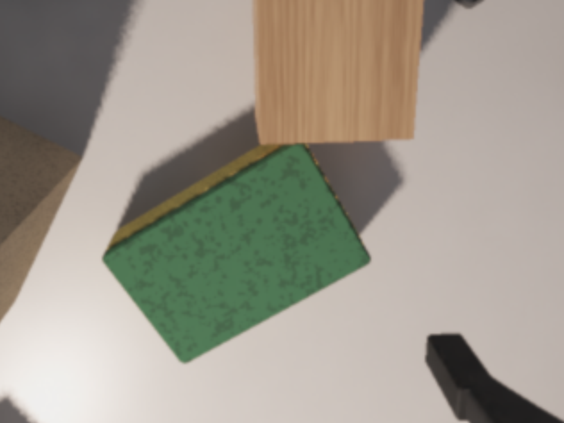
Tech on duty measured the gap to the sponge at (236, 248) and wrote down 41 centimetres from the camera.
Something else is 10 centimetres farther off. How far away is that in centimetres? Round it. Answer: 51 centimetres.
